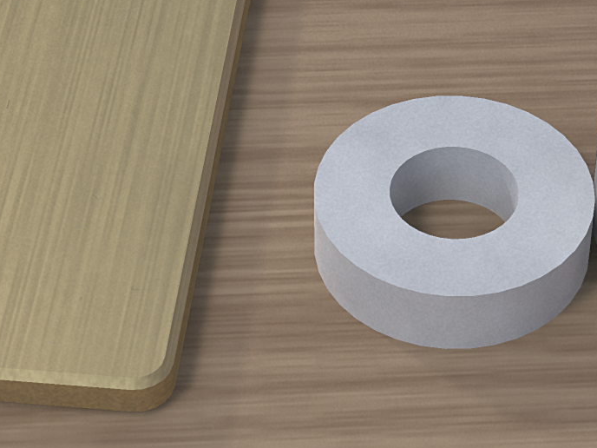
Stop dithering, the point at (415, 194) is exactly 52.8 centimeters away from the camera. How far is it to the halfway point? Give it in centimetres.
26.4
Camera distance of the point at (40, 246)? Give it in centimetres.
51
